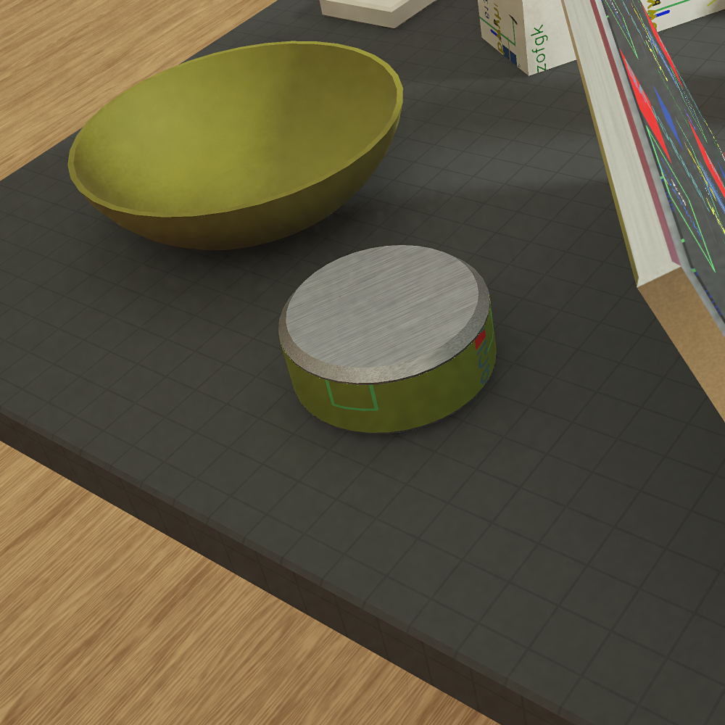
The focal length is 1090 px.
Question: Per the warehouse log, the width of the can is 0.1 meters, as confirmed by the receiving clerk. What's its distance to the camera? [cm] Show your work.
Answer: True size ≈ 10.0 cm (from the question)
Opposite edges: (287, 365), (491, 314)
Size in the image = √((491 − 287)² + (365 − 314)²) = 210 px
Distance = focal length × true size / size in the image = 1090 × 10.0 / 210 = 51.9 cm
